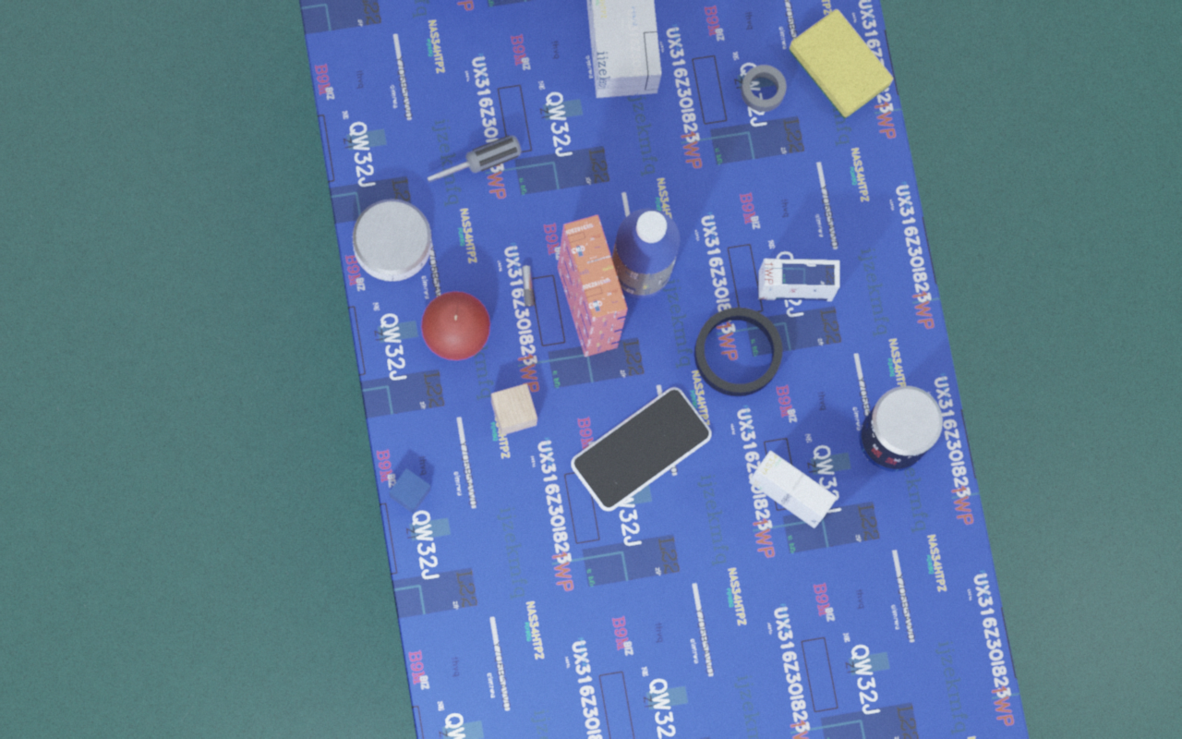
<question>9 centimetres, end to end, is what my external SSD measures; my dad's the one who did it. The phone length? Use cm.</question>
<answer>about 14 centimetres</answer>
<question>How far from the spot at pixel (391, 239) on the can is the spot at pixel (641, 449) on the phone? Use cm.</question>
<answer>about 35 centimetres</answer>
